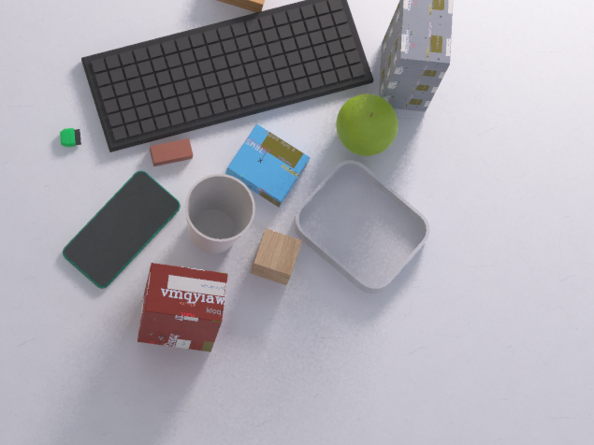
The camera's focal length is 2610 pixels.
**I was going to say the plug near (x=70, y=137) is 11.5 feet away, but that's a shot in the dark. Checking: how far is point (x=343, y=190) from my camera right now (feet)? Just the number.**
11.1

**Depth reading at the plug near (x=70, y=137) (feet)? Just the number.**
11

